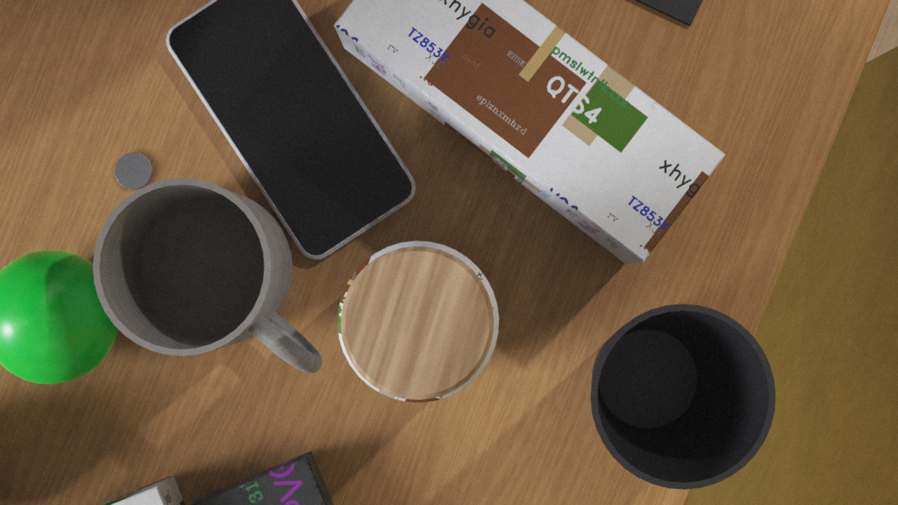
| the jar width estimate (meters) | 0.067 |
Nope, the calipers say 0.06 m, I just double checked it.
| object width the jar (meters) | 0.06 |
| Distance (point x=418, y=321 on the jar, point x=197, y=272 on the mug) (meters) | 0.166 |
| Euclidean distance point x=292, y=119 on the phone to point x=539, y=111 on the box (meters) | 0.124 |
